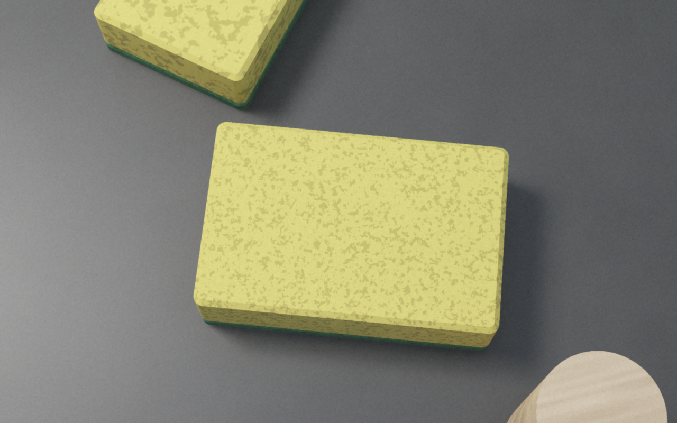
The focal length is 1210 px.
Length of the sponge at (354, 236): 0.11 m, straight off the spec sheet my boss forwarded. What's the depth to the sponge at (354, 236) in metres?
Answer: That's 0.44 m.
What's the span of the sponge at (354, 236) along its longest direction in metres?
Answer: You said it's 0.11 m.
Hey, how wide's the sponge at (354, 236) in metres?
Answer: 0.08 m
